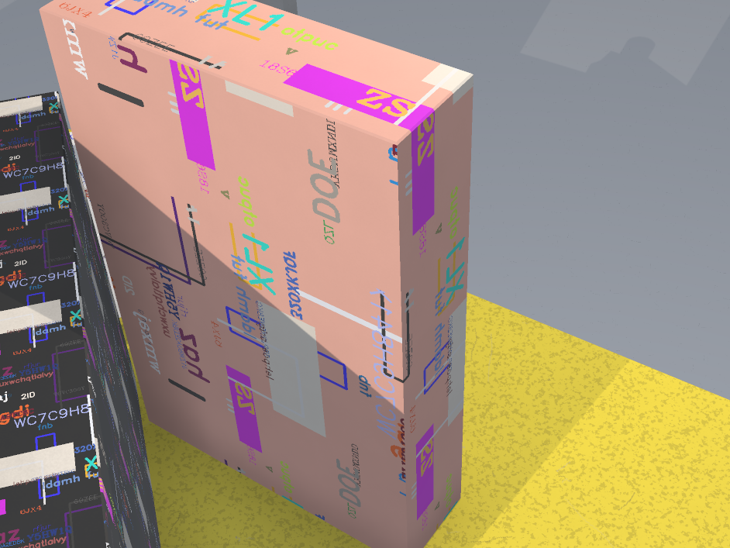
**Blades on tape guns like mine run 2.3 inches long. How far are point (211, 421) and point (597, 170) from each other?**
approx. 64.3 inches

